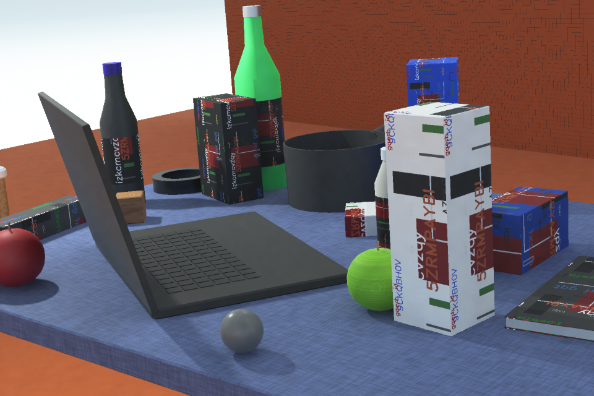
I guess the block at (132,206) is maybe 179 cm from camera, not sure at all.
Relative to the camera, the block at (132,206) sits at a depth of 151 cm.
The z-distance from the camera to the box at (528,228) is 115.8 cm.
